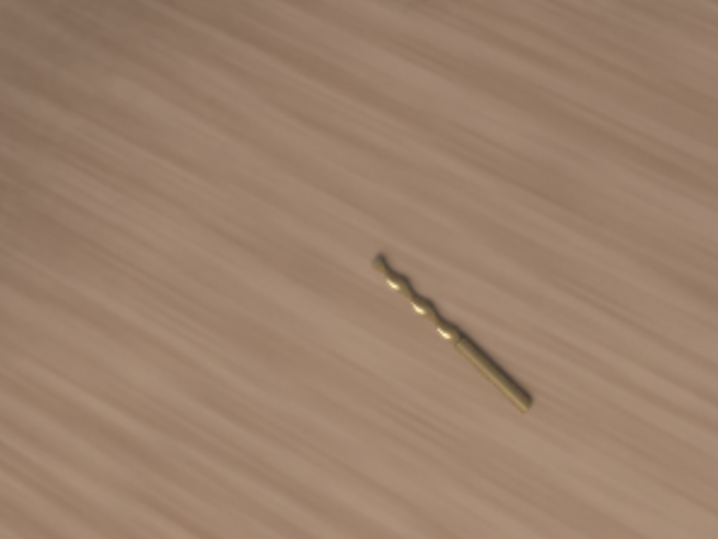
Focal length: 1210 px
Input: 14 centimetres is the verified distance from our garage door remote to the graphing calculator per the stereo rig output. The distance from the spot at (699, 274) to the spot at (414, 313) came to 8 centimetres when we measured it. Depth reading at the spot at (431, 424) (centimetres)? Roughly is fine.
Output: 34 centimetres.
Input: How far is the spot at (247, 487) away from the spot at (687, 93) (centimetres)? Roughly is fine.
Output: 17 centimetres
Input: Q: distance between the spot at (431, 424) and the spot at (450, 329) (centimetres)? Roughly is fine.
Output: Straight line: 3 centimetres.
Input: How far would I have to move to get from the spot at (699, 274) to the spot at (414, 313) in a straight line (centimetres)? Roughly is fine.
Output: I'll go with the given 8 centimetres.
